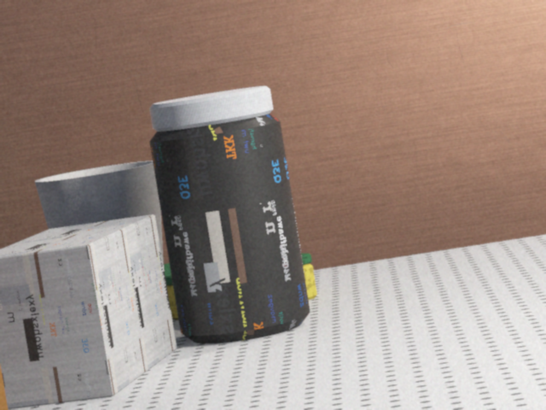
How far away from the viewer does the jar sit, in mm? Approximately 1112 mm.
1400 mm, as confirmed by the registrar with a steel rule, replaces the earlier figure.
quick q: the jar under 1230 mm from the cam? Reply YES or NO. NO.
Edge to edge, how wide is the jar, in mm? Approximately 90 mm.
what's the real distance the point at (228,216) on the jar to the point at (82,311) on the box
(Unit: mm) Approximately 169 mm.
